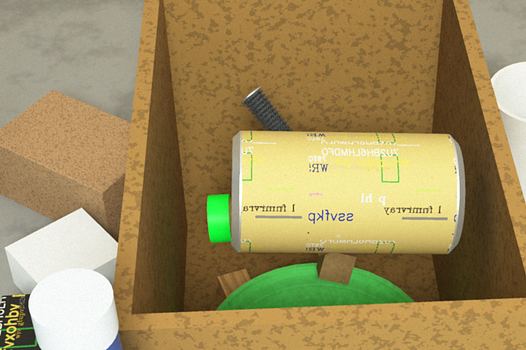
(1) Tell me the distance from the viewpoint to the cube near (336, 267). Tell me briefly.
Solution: About 29.5 inches.
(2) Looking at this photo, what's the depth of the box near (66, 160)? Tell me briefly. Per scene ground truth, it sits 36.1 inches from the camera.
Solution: Using the given value, 36.1 inches.
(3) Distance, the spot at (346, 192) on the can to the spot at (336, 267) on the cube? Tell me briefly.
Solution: 7.4 inches
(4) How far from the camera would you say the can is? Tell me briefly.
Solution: The depth is 25.3 inches.
